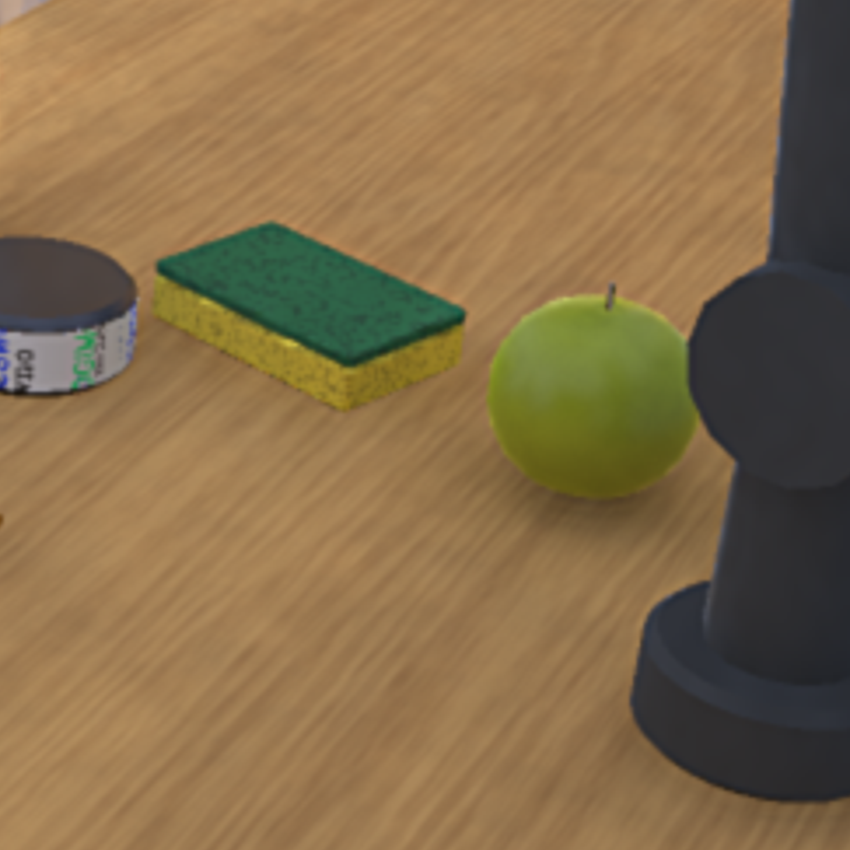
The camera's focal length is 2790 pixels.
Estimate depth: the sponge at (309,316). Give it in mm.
1118 mm.
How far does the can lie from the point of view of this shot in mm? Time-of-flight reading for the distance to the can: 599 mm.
599 mm.
